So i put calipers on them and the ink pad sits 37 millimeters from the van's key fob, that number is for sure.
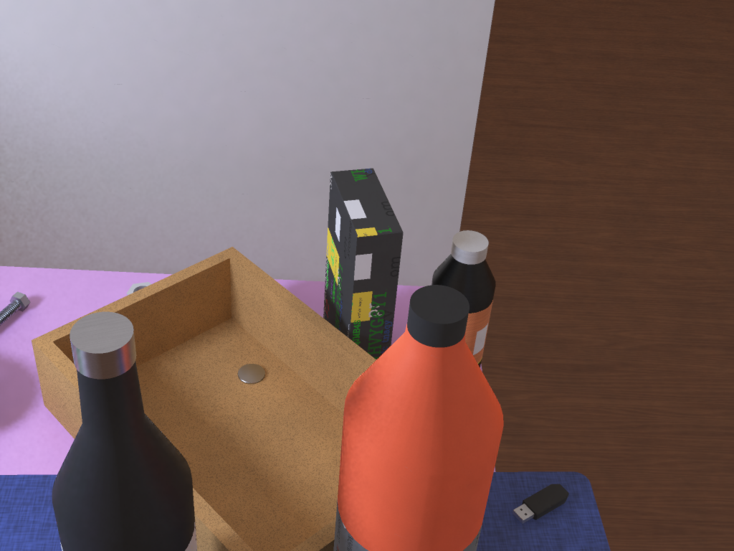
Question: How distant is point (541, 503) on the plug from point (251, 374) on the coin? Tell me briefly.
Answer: Close to 275 millimeters.

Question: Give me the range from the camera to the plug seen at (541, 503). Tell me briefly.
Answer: It's 787 millimeters away.

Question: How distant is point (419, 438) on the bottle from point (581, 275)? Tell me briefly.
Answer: roughly 1808 millimeters

